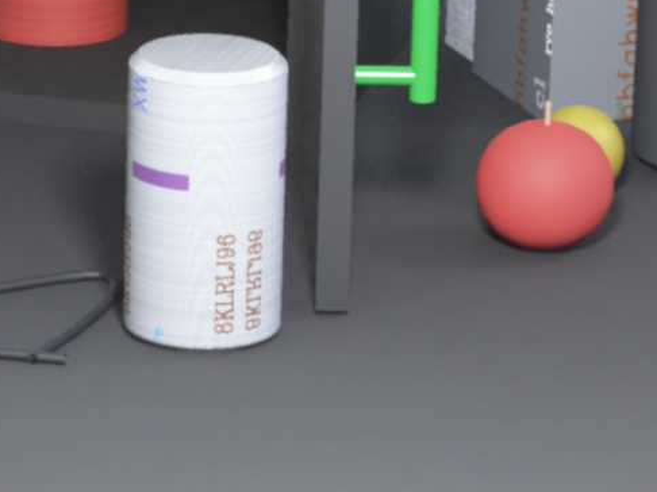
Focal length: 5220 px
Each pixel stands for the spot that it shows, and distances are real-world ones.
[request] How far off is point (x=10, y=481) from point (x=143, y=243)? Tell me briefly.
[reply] About 0.17 metres.
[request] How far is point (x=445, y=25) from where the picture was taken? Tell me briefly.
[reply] 2.65 metres or so.
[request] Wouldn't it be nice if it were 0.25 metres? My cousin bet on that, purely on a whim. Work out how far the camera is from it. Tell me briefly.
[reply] Estimated at 2.65 metres.
